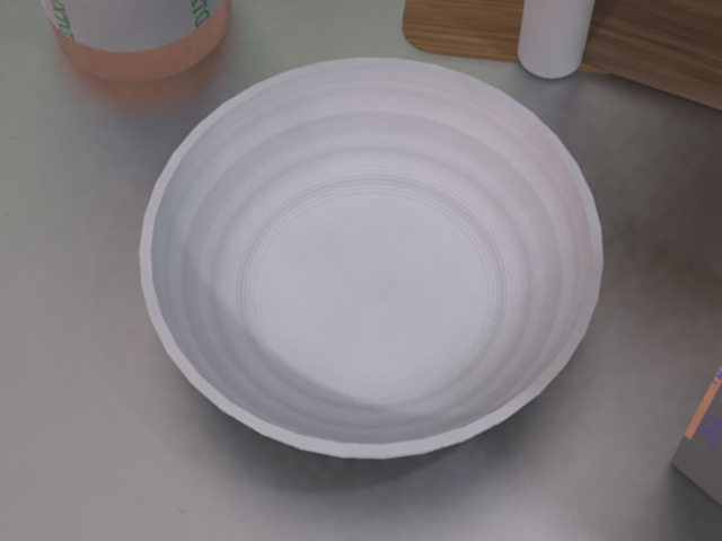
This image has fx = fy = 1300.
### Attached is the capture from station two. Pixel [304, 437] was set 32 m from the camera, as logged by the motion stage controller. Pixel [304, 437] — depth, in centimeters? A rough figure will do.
32 m can't be right. It looks like about 32 centimetres.

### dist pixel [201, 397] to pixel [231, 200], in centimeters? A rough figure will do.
About 6 centimetres

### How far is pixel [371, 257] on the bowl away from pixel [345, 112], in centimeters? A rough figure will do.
About 4 centimetres

